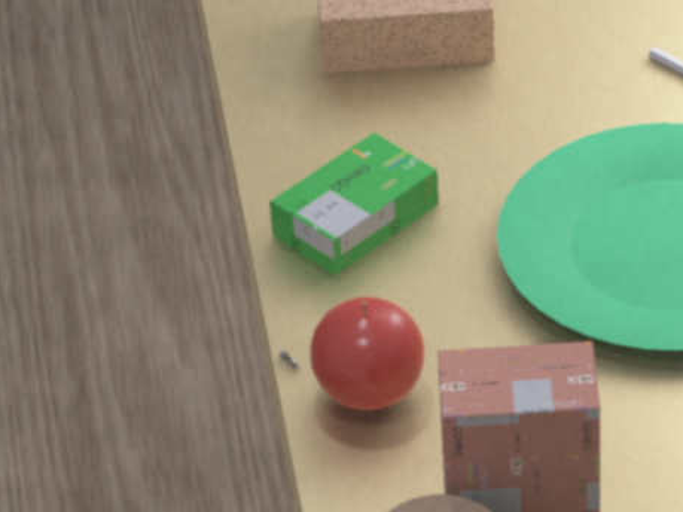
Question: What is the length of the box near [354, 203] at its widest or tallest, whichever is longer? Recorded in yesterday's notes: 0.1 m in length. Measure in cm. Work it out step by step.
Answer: Actual size = 10.0 cm (as stated)
So the length is 10.0 cm.
